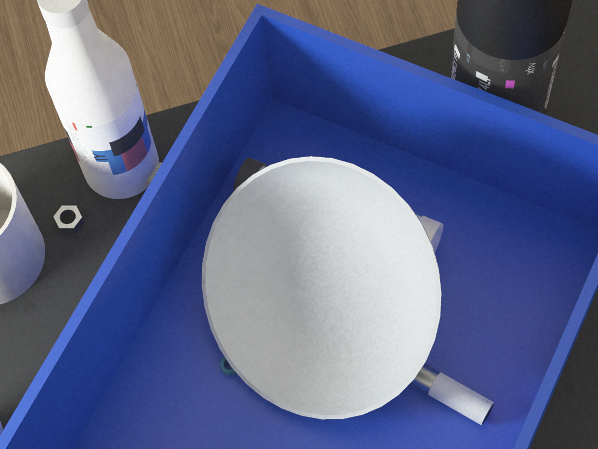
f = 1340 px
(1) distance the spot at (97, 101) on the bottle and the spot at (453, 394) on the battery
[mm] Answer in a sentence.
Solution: Taking depth into account, the spot at (97, 101) on the bottle and the spot at (453, 394) on the battery are 320 millimetres apart.
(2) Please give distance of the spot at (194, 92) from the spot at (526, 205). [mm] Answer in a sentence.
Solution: Going straight from the spot at (194, 92) to the spot at (526, 205) covers 1103 millimetres.
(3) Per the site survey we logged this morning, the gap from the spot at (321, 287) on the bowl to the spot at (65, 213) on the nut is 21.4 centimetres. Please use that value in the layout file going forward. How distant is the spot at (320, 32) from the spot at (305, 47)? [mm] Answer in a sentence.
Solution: The Euclidean distance from the spot at (305, 47) to the spot at (320, 32) measures 23 millimetres.
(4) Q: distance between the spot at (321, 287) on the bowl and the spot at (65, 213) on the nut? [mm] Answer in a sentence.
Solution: The distance from the spot at (321, 287) on the bowl to the spot at (65, 213) on the nut is 214 millimetres.
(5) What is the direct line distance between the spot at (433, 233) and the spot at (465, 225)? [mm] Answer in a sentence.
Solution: Measured point to point, the spot at (433, 233) and the spot at (465, 225) are 62 millimetres apart.
